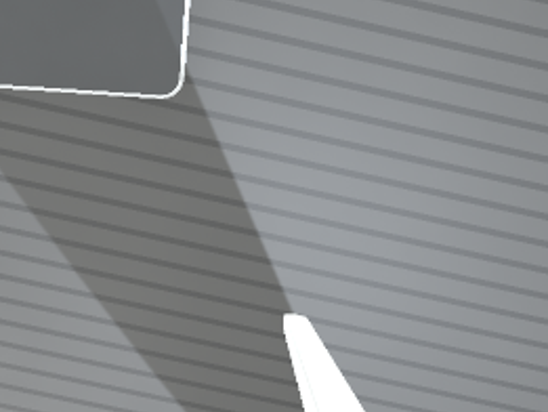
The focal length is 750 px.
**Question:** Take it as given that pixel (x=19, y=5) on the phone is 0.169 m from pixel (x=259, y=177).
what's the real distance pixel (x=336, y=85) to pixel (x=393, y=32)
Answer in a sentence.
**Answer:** Going straight from pixel (x=336, y=85) to pixel (x=393, y=32) covers 0.041 m.

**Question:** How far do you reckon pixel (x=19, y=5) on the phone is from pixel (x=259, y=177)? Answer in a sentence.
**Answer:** Taking depth into account, pixel (x=19, y=5) on the phone and pixel (x=259, y=177) are 0.169 m apart.

